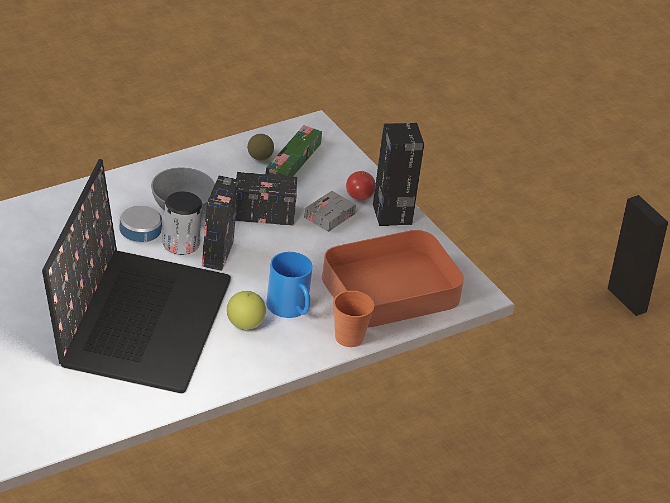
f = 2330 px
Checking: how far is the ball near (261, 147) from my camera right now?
Depth: 4.91 metres.
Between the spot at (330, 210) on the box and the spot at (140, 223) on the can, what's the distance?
Straight line: 0.4 metres.
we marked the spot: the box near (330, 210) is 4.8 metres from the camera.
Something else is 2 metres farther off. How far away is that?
That comes to 6.8 metres.
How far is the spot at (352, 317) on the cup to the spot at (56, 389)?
0.58 metres
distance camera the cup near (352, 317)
It's 4.45 metres away.
